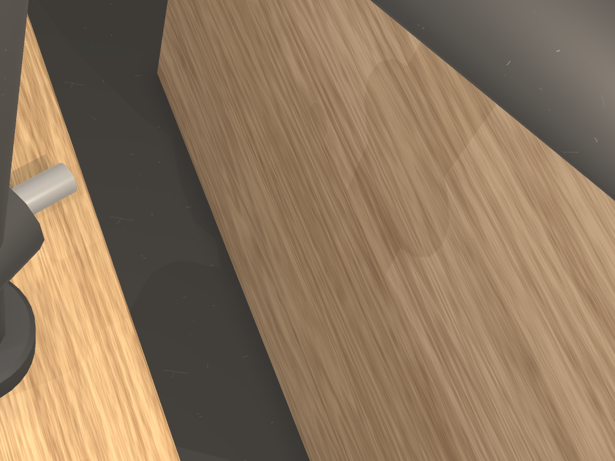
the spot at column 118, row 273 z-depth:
1599 millimetres.
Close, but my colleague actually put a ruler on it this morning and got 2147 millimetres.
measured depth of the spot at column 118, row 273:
2147 millimetres.
